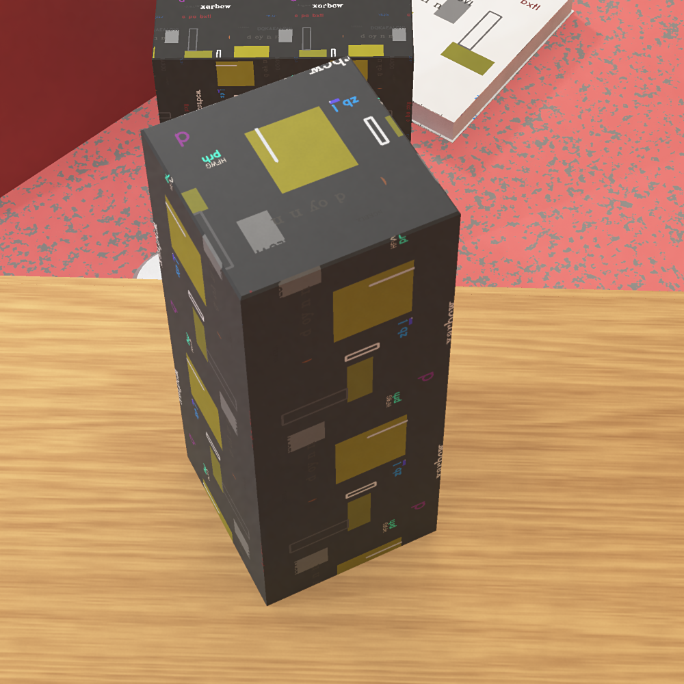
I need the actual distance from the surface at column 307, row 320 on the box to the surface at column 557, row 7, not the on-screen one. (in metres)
approx. 0.913 m

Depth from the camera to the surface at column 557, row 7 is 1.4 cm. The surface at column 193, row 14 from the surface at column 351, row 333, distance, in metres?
approx. 0.618 m

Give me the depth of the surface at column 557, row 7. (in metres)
That 1.4 cm doesn't fit this picture. I'd estimate 1.363 m.

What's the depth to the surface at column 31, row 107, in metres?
approx. 1.244 m

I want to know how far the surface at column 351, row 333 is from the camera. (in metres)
approx. 0.521 m

